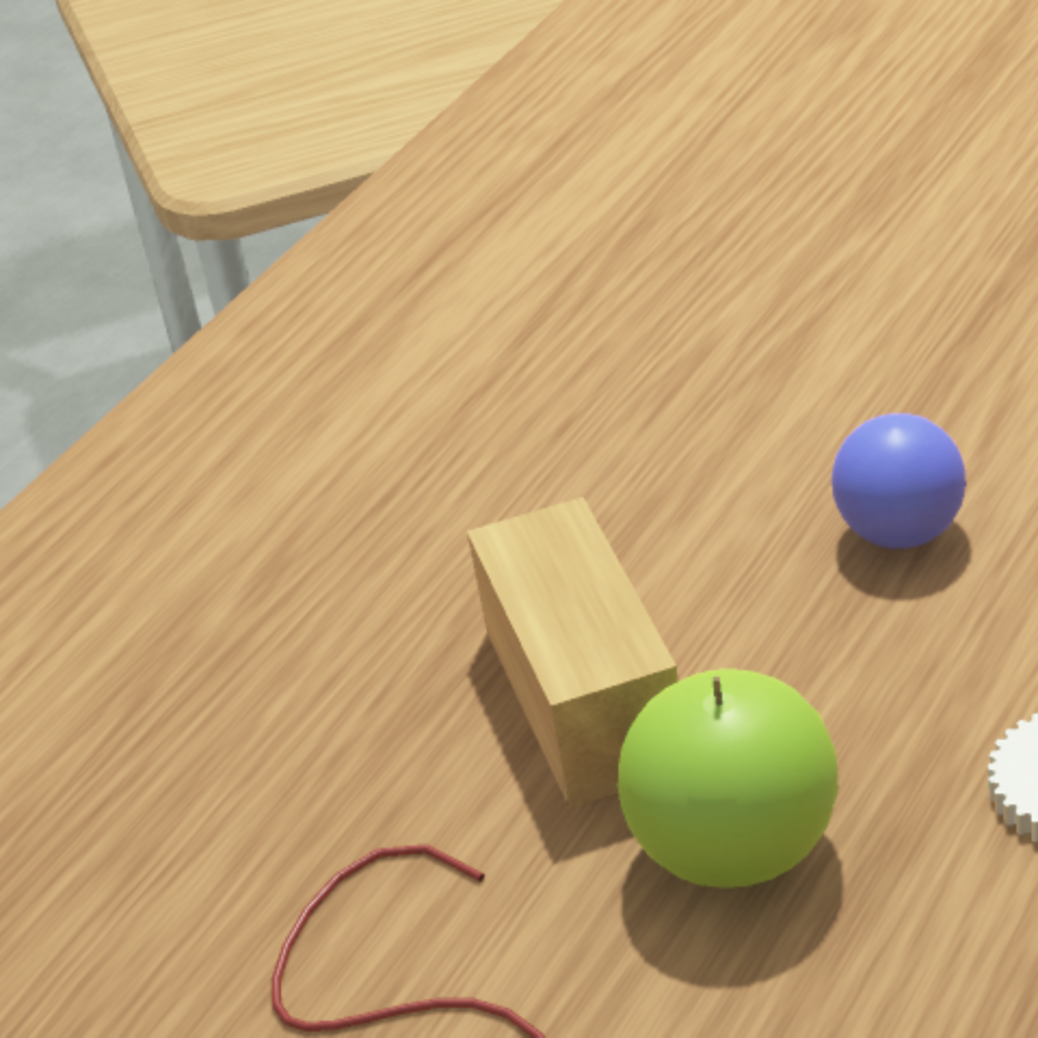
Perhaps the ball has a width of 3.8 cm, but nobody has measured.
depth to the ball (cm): 92.2
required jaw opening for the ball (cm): 4.9
